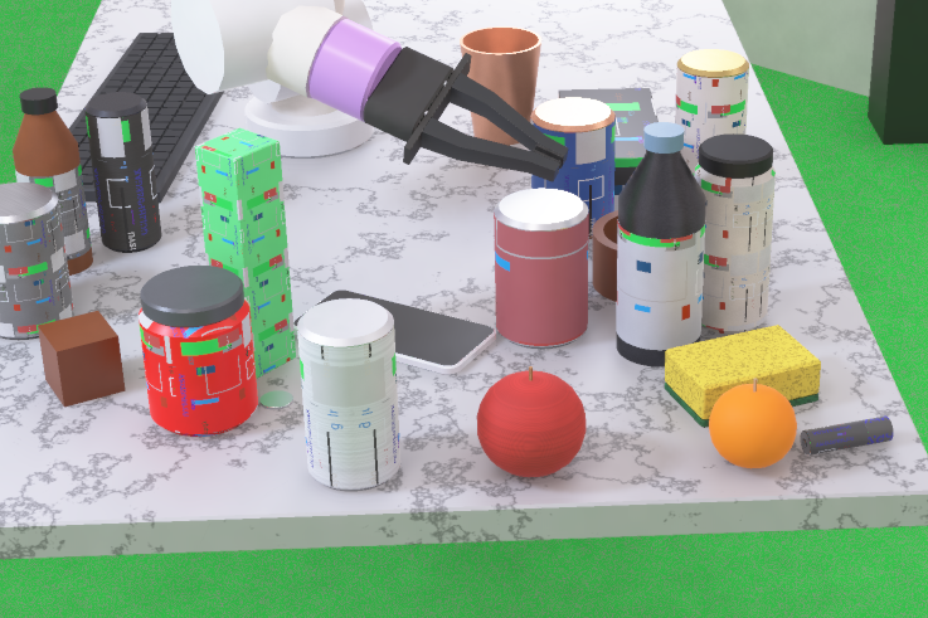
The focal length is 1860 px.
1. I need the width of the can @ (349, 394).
0.07 metres
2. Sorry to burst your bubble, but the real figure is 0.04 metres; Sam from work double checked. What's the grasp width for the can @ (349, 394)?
0.04 metres
